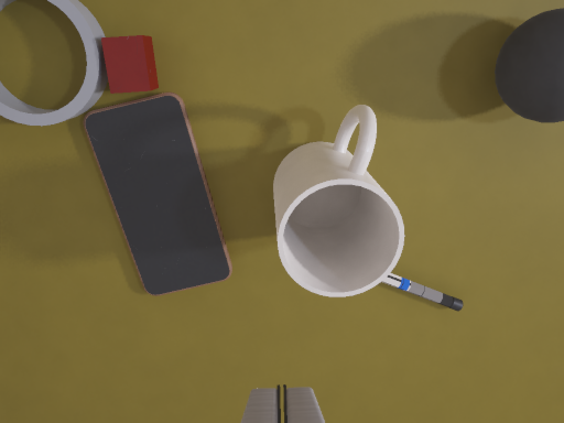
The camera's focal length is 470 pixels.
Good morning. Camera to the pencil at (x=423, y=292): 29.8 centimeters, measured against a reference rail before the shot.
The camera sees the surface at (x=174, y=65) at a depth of 25.5 centimeters.
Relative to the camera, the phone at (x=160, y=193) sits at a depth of 27.1 centimeters.
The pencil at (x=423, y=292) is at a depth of 29.8 centimeters.
